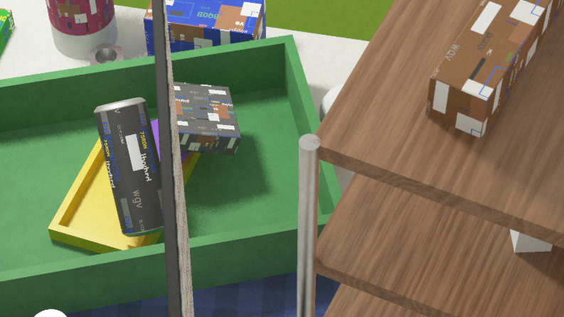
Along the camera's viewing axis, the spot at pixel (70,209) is 53.5 inches out.
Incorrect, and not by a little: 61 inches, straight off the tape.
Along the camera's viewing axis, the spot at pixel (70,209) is 61 inches out.
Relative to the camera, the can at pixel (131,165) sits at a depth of 57.4 inches.
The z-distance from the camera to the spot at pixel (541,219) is 37.5 inches.
